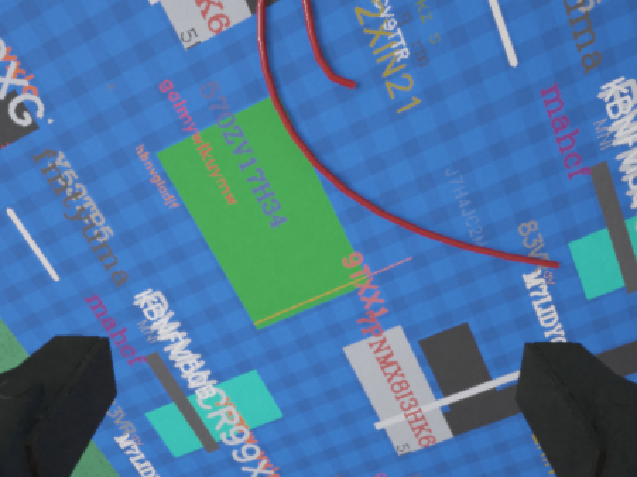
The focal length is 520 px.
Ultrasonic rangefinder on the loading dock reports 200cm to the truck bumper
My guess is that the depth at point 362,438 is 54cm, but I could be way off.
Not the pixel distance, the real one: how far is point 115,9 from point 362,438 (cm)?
37.3cm
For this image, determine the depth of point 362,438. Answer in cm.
44.1cm
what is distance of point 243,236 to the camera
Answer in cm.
38.3cm
